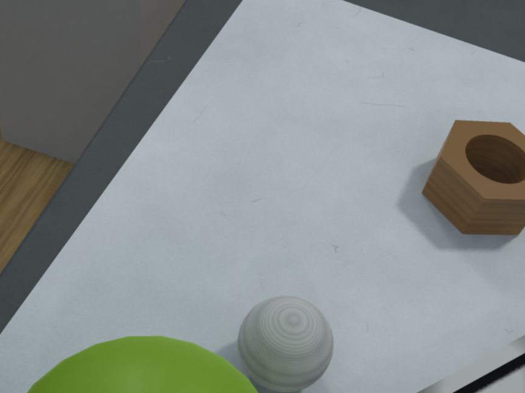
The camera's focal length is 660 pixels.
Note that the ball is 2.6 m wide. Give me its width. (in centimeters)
It looks closer to 2.6 cm, so I'd double-check that 2.6 m.
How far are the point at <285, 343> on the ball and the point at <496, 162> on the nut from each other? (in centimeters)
12.8 cm.
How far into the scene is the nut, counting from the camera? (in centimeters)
25.4 cm.
